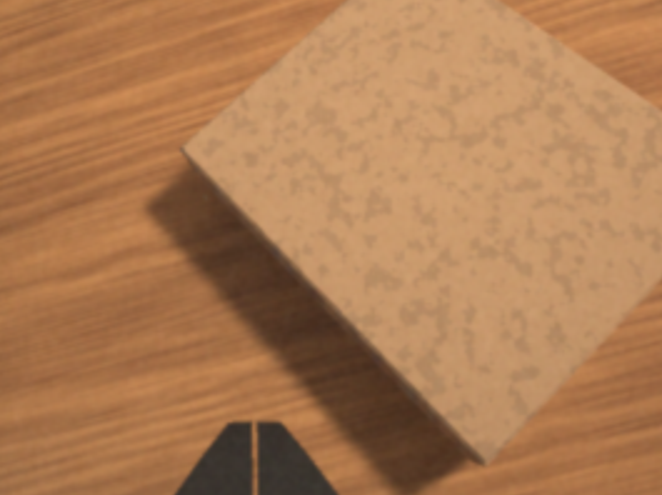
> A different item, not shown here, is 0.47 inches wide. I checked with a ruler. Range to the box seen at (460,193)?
5.8 inches.
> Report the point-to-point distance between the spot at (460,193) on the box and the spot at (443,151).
0.4 inches.
